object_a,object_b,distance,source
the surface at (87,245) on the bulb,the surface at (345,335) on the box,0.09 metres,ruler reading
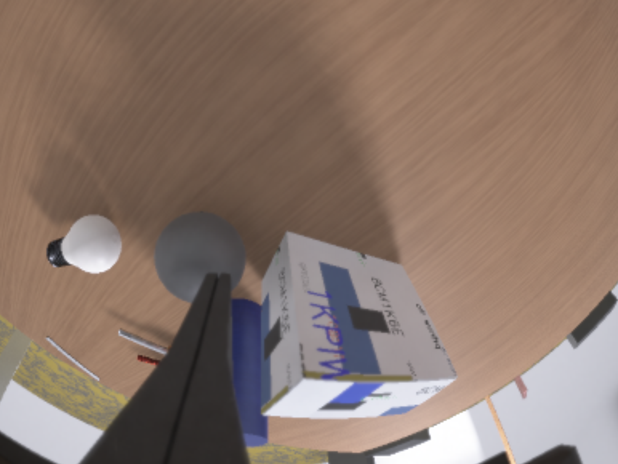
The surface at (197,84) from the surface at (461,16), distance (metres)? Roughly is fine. 0.1 metres.
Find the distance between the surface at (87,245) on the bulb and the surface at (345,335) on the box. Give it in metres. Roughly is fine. 0.09 metres.
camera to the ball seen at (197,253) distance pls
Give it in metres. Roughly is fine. 0.07 metres.
